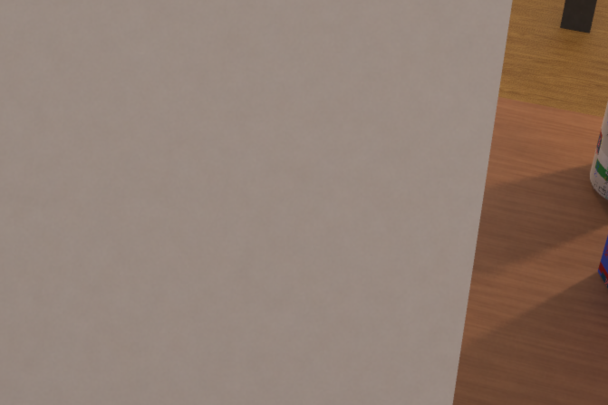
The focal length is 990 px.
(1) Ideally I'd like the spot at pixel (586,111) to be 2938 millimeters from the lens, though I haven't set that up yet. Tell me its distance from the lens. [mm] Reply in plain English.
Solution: Maybe 2361 millimeters.
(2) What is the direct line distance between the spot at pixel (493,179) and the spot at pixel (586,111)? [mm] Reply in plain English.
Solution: Looks like 1565 millimeters.
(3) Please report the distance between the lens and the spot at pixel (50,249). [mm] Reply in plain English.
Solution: 349 millimeters from the camera.
